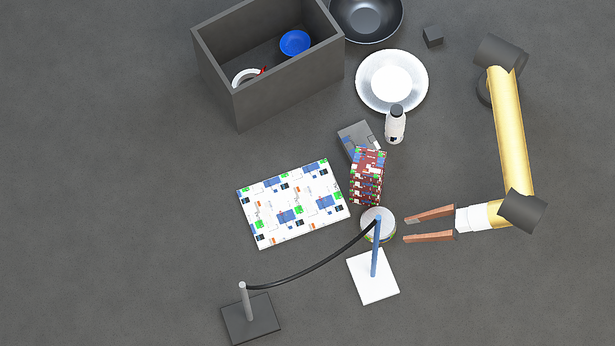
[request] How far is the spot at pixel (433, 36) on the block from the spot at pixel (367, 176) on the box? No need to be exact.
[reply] Approx. 49 centimeters
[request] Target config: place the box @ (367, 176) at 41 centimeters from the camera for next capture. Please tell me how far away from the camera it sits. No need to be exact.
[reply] Approx. 268 centimeters
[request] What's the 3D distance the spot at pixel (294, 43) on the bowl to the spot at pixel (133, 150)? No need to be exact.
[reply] Approx. 48 centimeters
